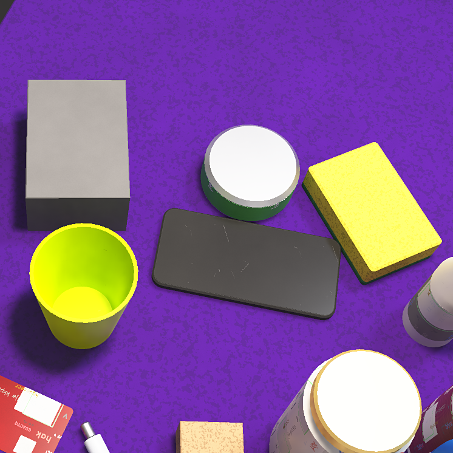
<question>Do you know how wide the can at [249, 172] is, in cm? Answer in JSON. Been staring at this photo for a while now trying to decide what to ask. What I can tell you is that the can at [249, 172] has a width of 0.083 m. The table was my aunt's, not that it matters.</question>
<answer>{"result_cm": 8.3}</answer>
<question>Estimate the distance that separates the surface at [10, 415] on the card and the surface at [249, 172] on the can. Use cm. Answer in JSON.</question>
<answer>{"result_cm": 29.3}</answer>
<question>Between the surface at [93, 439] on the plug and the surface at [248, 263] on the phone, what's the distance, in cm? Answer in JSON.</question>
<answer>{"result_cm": 20.6}</answer>
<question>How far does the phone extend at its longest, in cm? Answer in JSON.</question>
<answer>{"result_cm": 15.8}</answer>
